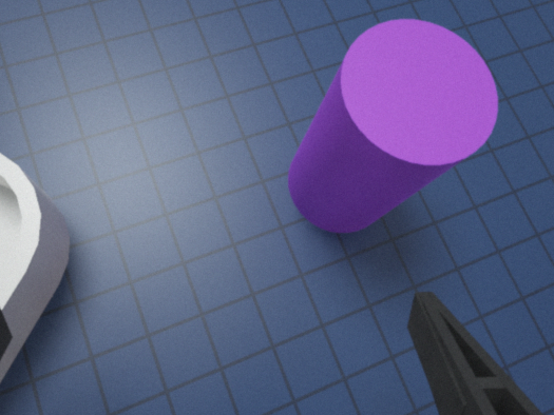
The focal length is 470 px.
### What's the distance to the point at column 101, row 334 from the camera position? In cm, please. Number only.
15.7

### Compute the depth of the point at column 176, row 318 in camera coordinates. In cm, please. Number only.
16.2

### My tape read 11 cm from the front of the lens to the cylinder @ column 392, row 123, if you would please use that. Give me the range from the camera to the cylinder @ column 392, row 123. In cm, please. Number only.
11

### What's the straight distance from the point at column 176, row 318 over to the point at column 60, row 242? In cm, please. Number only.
4.5

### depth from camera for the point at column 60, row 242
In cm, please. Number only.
14.8

